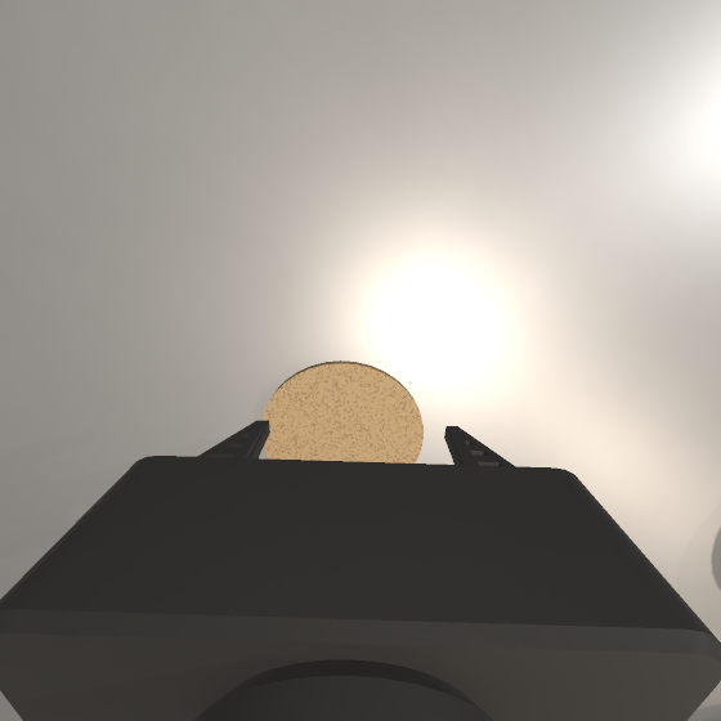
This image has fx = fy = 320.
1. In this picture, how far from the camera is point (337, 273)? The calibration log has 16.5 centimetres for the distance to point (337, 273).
That's given as 16.5 centimetres.
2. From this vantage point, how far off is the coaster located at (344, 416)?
19.2 centimetres.
